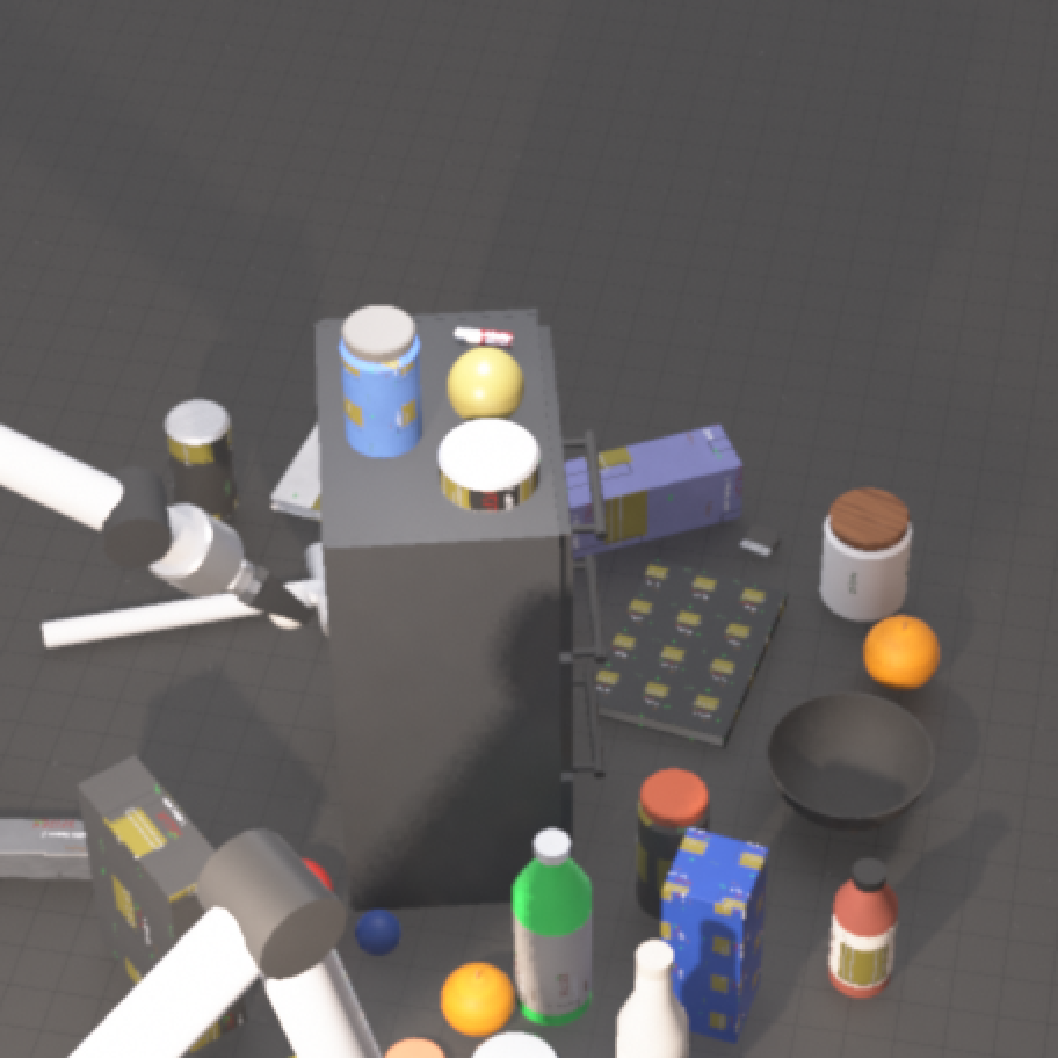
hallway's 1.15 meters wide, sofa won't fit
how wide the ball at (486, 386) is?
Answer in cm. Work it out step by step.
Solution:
Depth: about 283.8 cm
Edges: (448, 385), (523, 385)
Size in the image = 523 - 448 = 75 px
Focal length: about 3340 px
Physical size = depth * size in the image / focal length = 283.8 * 75 / 3340 = 6.4 cm
